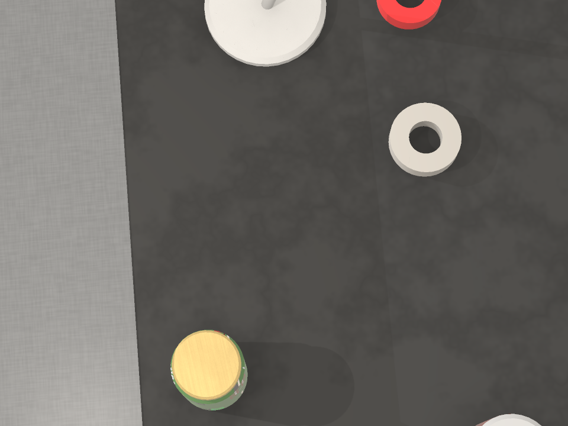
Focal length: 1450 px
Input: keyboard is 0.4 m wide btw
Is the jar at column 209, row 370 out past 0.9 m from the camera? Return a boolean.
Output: true
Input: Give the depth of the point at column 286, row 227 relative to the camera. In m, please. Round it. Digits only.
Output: 1.4
